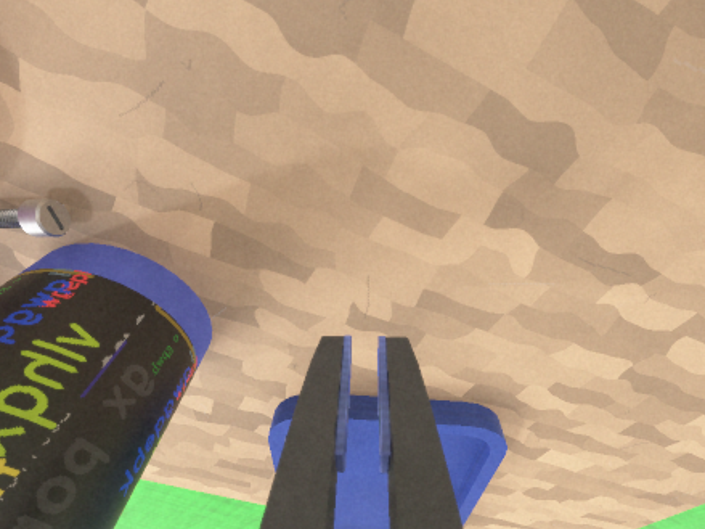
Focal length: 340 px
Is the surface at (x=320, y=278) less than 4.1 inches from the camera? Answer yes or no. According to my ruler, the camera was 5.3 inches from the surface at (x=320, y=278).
no
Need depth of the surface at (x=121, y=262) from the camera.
5 inches
